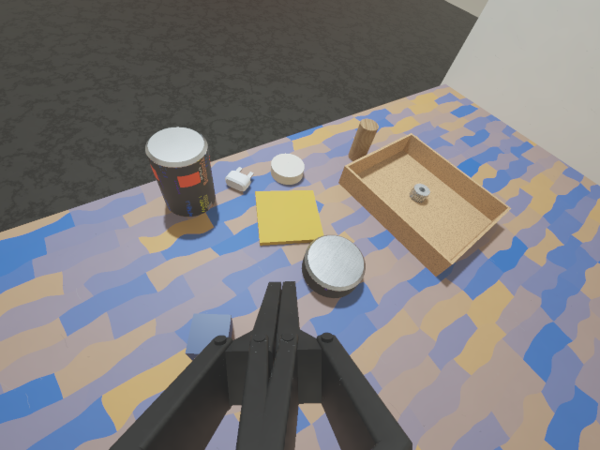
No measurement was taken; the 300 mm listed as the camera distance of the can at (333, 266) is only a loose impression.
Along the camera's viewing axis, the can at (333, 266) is 370 mm out.
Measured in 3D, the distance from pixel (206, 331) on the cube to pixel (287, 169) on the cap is 290 mm.
